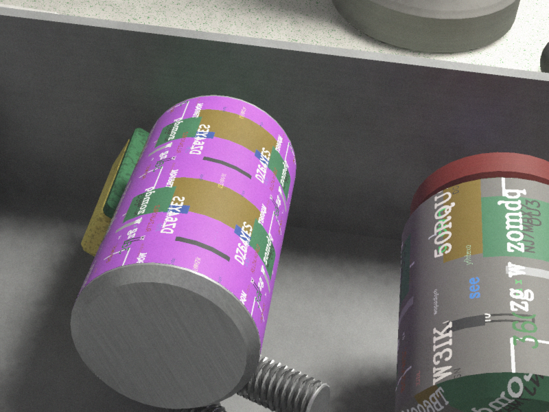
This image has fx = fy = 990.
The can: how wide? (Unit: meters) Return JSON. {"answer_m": 0.064}
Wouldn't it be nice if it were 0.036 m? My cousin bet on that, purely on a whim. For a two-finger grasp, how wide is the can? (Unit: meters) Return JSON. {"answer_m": 0.064}
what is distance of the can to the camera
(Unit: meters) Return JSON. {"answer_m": 0.325}
